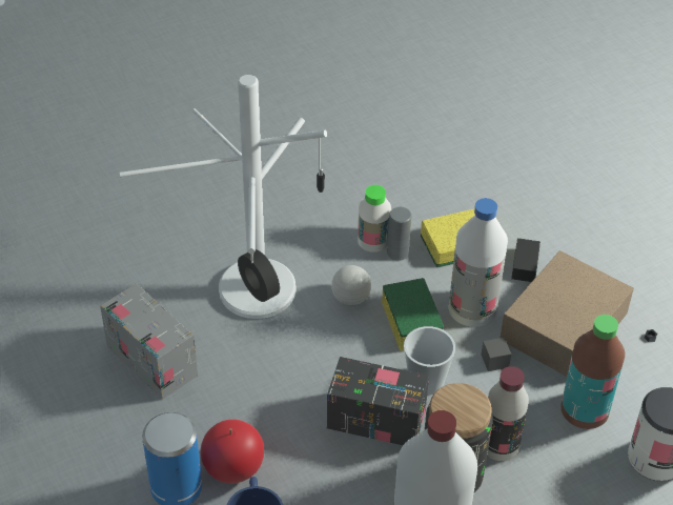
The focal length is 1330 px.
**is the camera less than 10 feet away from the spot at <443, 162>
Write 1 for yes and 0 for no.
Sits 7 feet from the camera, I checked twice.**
1

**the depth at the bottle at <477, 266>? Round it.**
6 feet

